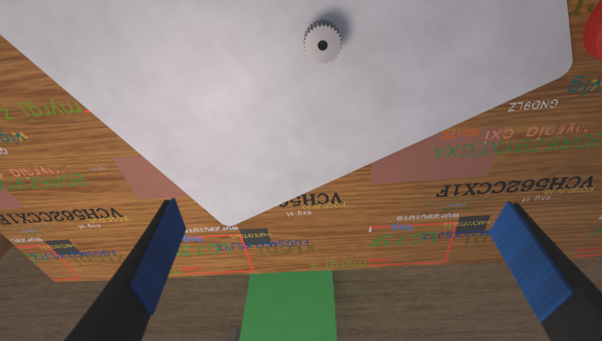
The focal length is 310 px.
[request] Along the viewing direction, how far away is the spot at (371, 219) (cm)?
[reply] 53.1 cm, roughly.
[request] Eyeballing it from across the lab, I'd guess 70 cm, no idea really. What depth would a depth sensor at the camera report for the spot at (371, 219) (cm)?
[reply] It's about 53.1 cm away.
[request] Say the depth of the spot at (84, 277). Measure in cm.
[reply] It's 66.5 cm away.
